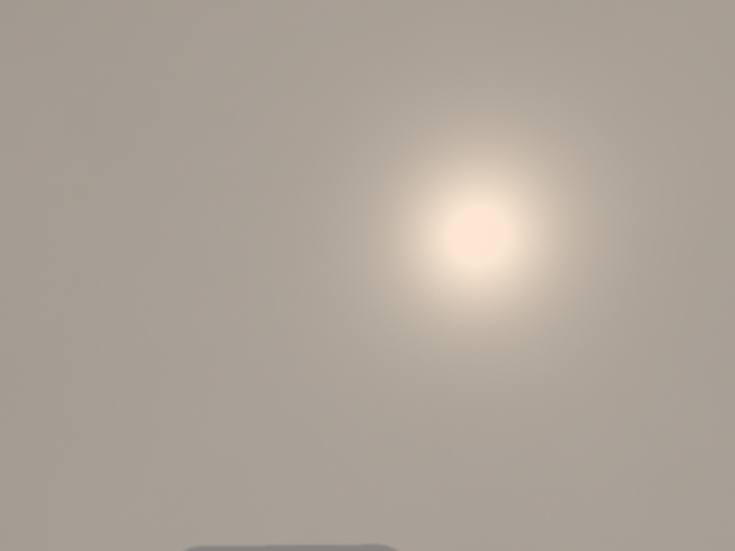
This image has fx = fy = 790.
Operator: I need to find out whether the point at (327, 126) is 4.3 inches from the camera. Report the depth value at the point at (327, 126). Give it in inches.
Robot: approximately 6.8 inches
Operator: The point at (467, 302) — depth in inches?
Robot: approximately 6.5 inches
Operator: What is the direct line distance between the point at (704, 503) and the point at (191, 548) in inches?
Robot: approximately 4.1 inches
